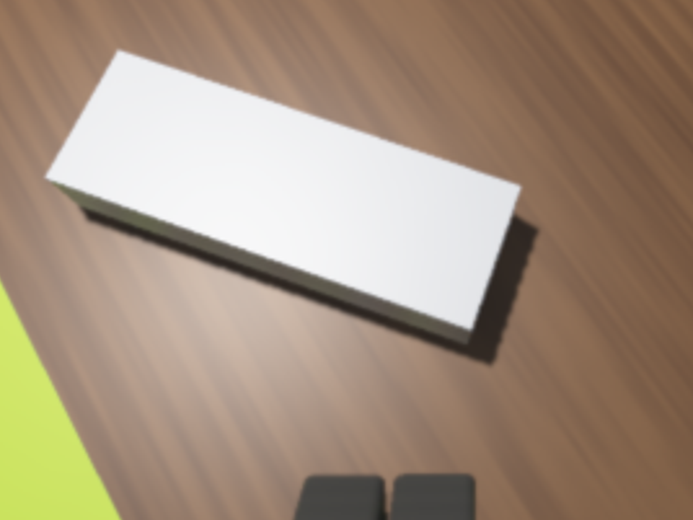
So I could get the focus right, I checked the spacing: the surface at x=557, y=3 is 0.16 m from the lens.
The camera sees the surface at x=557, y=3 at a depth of 0.16 m.
